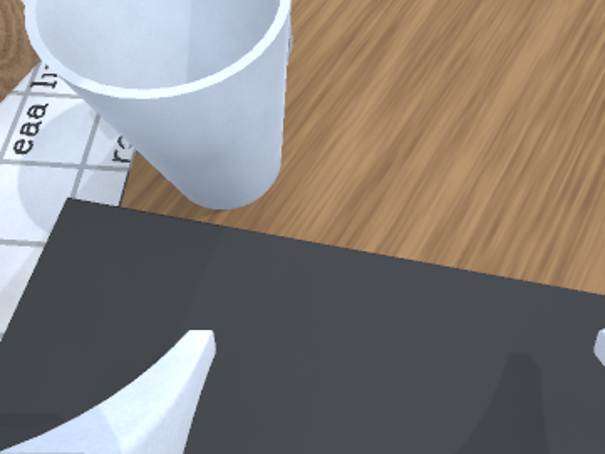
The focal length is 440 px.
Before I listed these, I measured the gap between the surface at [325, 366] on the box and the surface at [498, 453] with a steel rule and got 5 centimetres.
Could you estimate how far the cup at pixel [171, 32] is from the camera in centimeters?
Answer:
18.2 centimetres
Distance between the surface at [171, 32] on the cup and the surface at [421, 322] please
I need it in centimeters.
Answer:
14.9 centimetres
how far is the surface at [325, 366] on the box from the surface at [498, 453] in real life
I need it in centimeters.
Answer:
5 centimetres
